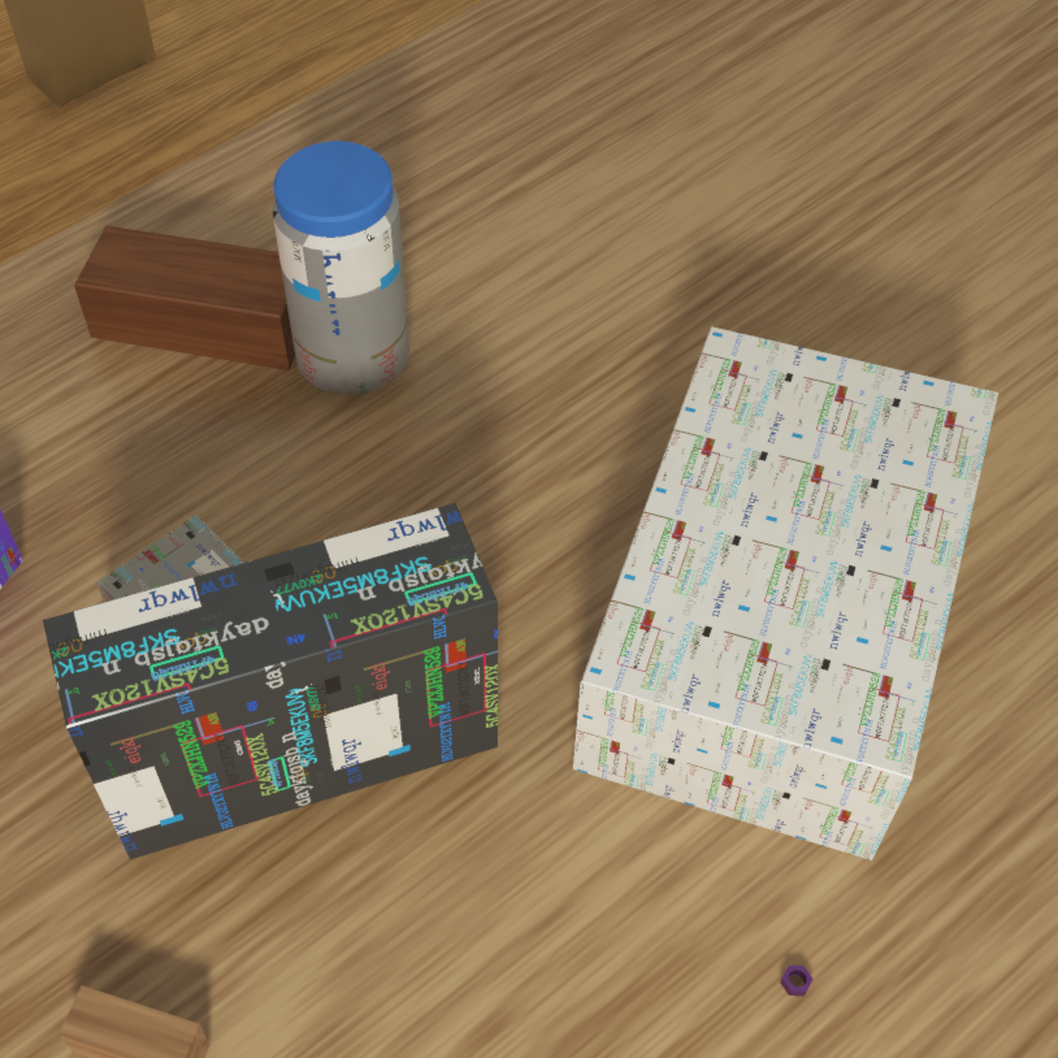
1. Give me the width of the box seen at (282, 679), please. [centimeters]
20.2
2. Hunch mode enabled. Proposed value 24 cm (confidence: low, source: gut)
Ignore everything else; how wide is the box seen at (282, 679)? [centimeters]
20.2
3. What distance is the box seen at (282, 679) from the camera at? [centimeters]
69.7
